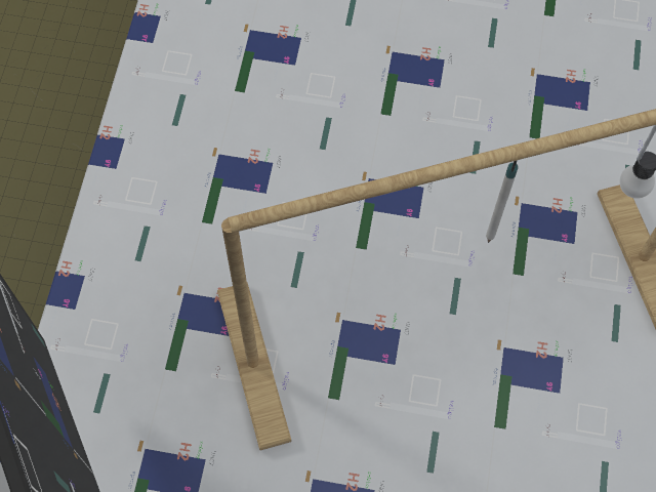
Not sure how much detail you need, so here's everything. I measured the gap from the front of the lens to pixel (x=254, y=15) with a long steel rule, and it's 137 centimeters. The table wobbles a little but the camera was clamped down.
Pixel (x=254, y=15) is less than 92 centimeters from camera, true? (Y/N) N
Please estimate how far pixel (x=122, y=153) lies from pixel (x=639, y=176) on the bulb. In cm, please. 59 centimeters
